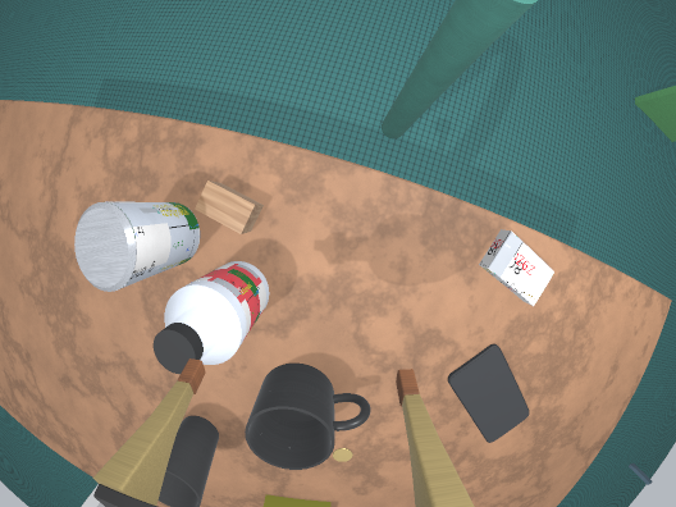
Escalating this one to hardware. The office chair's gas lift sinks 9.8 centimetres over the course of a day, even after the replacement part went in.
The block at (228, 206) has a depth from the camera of 26.1 centimetres.
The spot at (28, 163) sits 27.8 centimetres from the camera.
